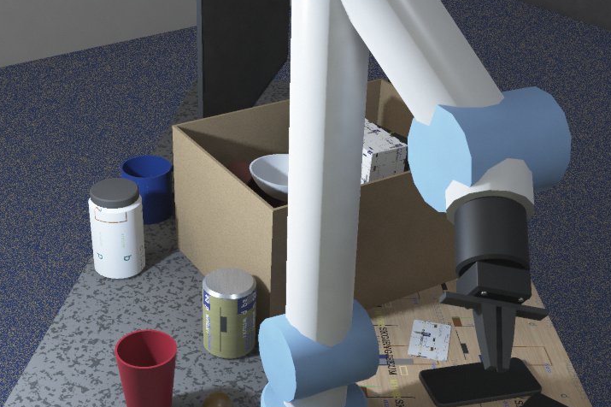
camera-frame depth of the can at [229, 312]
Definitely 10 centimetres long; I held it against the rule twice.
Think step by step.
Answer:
Real size ~ 10.0 cm, as given
Edges: (229, 268), (229, 358)
Size in pixels = 358 - 268 = 90 px
Focal length ~ 910 px
Distance from the camera = focal length * real size / size in pixels = 910 * 10.0 / 90 = 101.1 cm
